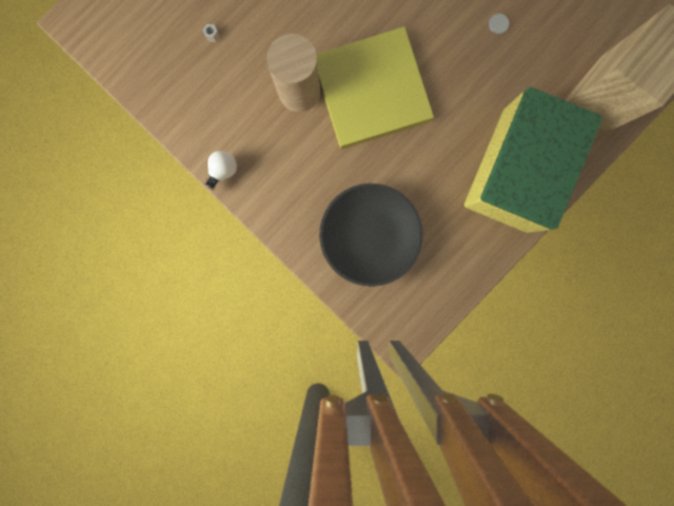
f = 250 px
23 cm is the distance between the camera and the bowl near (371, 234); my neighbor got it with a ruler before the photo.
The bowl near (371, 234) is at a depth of 23 cm.
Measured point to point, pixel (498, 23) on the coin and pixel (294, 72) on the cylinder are 20.2 cm apart.
